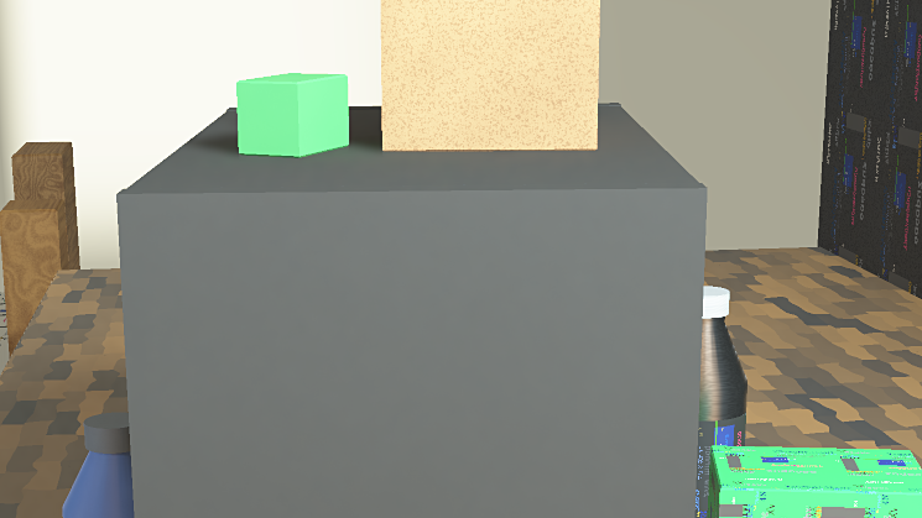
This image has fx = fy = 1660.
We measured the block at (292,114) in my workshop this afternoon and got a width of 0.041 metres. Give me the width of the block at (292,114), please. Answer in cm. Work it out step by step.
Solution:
True size ≈ 4.1 cm, as given
So the width is 4.1 cm.
